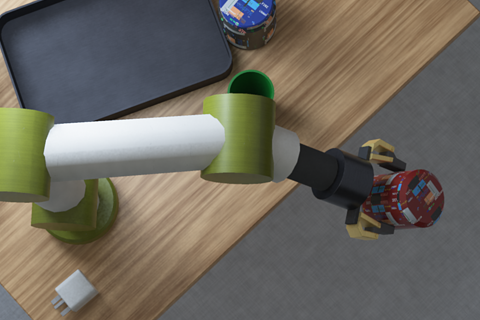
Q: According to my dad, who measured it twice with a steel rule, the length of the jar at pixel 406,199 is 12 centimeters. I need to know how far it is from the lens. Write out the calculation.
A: True span ~ 12.0 cm (given)
Edge pixels: (363, 203), (444, 196)
Span in pixels = sqrt((444 - 363)**2 + (203 - 196)**2) = 81 px
Focal length ~ 1350 px
Depth = focal length * true span / span in pixels = 1350 * 12.0 / 81 = 200.0 cm
